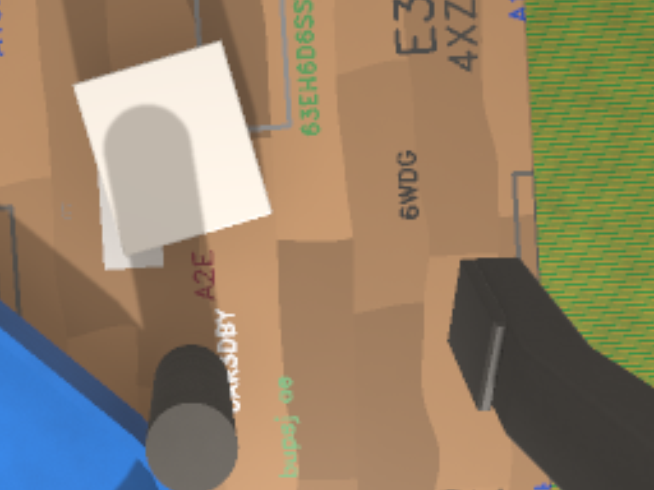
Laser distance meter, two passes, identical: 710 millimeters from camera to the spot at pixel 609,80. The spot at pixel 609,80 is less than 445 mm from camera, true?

No.

